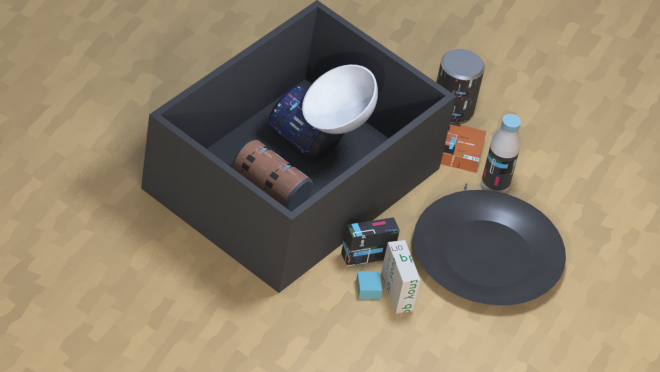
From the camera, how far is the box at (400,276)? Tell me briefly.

Its depth is about 387 centimeters.

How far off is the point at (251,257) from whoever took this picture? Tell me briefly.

391 centimeters.

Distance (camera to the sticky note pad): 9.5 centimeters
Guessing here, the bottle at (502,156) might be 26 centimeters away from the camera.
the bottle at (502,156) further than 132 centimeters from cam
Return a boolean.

true

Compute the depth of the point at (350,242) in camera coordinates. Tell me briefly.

It's 393 centimeters away.

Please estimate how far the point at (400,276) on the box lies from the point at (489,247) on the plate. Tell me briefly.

Estimated: 22 centimeters.

